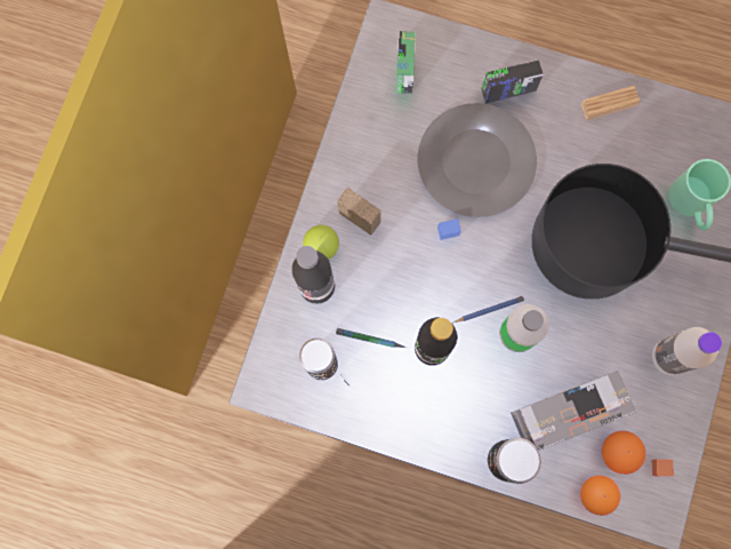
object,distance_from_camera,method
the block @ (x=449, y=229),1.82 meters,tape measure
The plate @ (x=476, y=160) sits 1.88 meters from the camera.
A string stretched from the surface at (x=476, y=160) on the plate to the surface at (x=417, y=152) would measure 0.12 meters.
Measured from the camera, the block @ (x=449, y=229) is 1.82 meters away.
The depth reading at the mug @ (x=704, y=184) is 1.87 meters.
